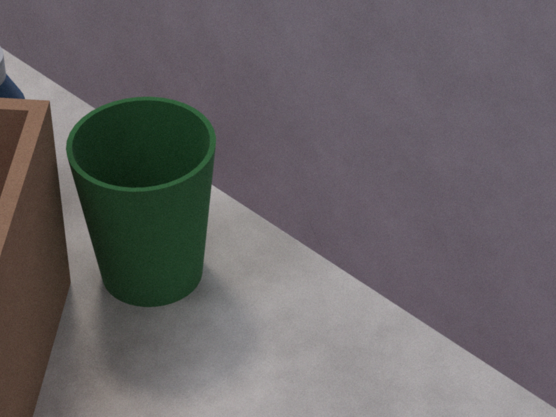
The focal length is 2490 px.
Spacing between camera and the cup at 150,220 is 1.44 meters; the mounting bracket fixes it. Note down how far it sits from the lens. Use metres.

1.44 meters.

